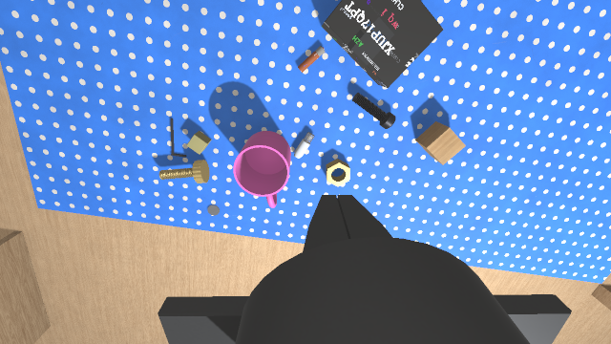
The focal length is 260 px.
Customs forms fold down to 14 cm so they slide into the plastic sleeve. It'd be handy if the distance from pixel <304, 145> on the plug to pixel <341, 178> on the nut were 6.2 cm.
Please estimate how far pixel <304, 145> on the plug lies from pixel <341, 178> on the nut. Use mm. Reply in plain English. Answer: Looks like 88 mm.
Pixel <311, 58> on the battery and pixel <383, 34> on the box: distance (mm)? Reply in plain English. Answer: approx 101 mm
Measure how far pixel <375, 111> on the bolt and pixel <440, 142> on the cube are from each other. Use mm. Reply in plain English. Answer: Roughly 109 mm.
